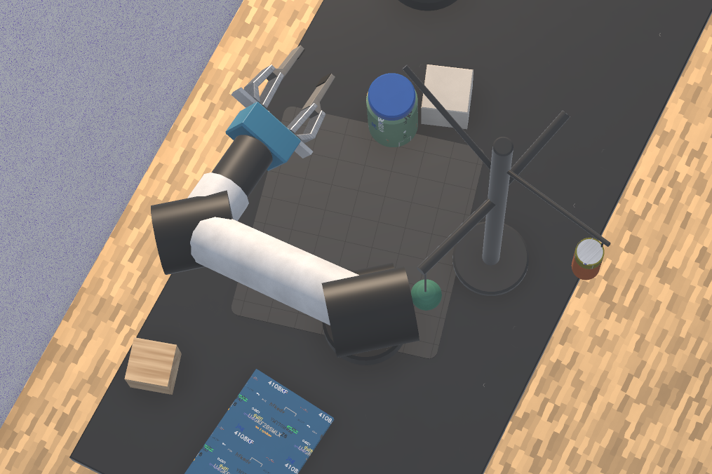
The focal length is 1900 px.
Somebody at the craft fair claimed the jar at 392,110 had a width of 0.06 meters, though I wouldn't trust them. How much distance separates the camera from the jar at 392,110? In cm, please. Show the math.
Real size: about 6.8 cm
Opposite edges: (367, 110), (417, 110)
Size in the image = 417 - 367 = 50 px
Distance from the camera = focal length * real size / size in the image = 1900 * 6.8 / 50 = 258.4 cm
